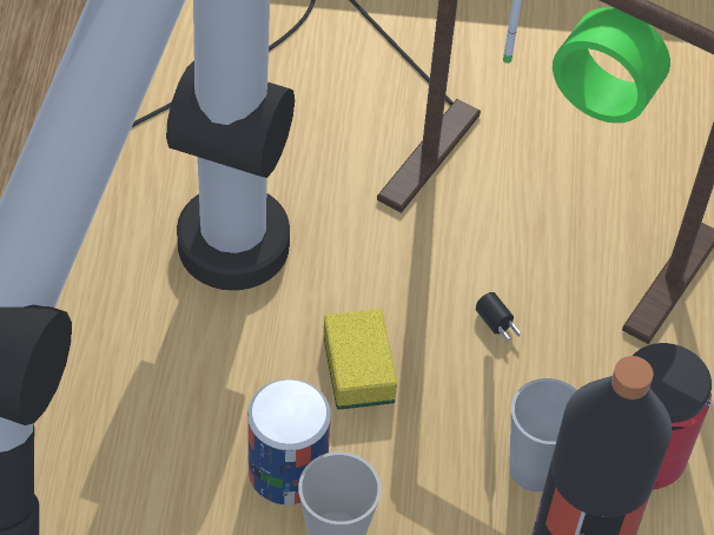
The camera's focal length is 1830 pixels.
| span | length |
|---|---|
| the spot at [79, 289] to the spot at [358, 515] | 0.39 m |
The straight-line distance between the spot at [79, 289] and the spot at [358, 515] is 0.39 m.
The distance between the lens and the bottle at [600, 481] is 1.53 m.
